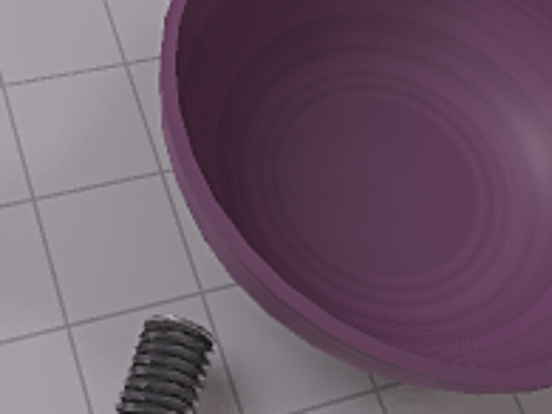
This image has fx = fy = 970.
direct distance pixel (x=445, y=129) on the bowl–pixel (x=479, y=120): 0.9 cm
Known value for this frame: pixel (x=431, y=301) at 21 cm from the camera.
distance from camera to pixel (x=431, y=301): 21 cm
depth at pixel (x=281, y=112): 22.1 cm
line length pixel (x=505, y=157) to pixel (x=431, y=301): 4.2 cm
